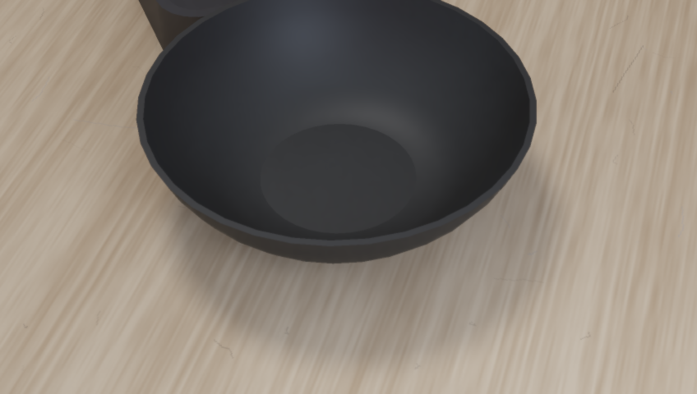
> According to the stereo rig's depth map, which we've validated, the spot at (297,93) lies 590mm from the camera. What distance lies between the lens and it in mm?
590mm
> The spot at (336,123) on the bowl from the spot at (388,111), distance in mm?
26mm
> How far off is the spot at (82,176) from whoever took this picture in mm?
566mm
